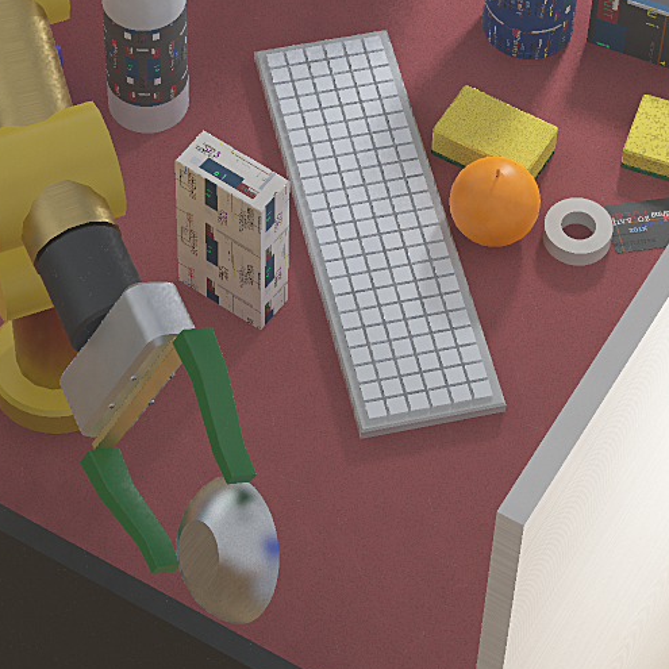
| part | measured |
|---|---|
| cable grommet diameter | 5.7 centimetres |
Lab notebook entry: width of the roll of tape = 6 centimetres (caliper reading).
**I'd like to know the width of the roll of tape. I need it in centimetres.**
6 centimetres

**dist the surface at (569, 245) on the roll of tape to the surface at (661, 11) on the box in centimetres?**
24 centimetres

